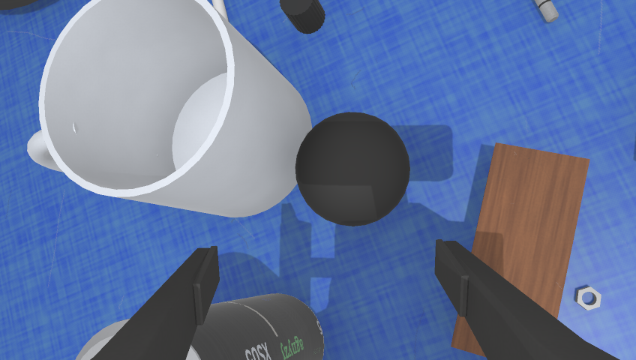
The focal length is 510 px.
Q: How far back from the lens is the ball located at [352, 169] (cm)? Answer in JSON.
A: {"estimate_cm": 22.8}
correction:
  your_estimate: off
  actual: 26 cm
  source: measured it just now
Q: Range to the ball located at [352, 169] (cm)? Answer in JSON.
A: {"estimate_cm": 26}
